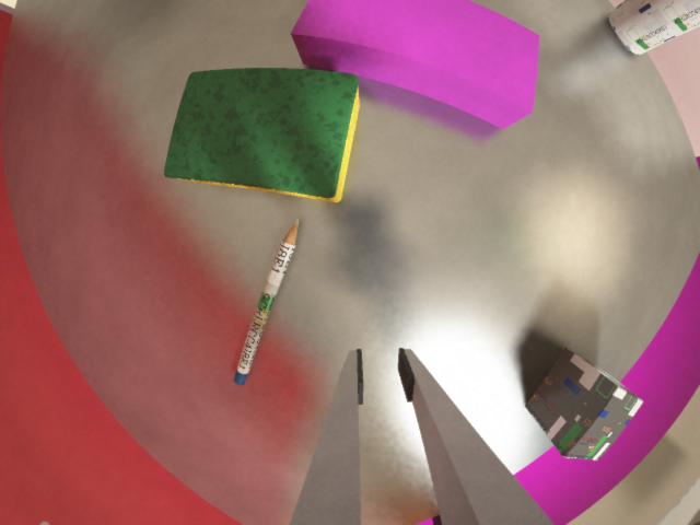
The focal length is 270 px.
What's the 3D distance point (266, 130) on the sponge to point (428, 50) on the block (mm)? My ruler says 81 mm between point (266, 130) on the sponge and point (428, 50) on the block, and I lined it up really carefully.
81

